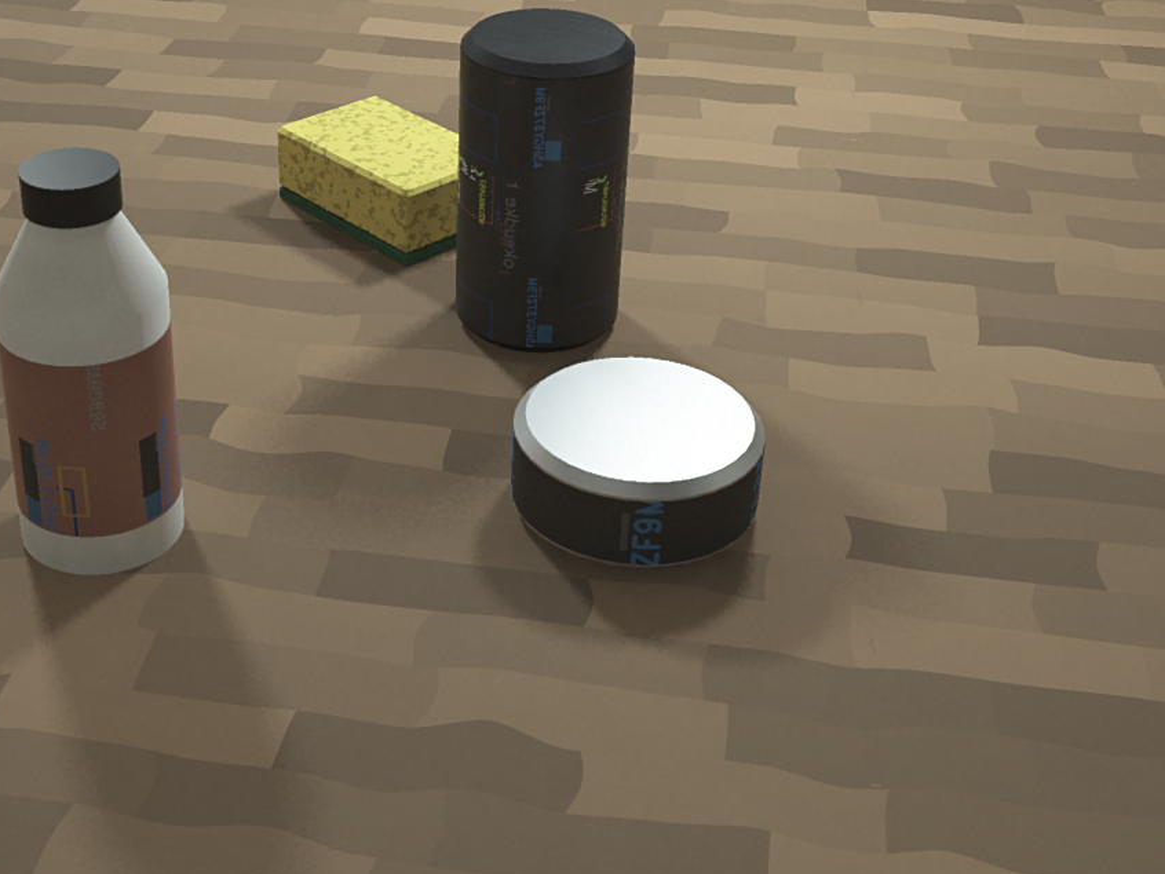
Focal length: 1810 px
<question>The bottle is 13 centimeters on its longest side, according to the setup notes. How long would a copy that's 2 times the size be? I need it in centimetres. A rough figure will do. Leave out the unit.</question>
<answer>26</answer>
